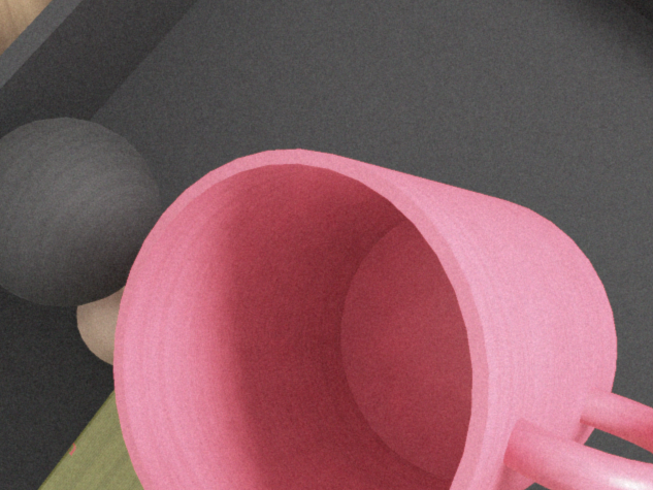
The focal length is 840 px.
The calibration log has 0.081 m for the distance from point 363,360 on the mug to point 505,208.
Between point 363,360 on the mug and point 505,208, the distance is 0.081 m.
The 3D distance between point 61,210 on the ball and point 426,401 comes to 0.127 m.
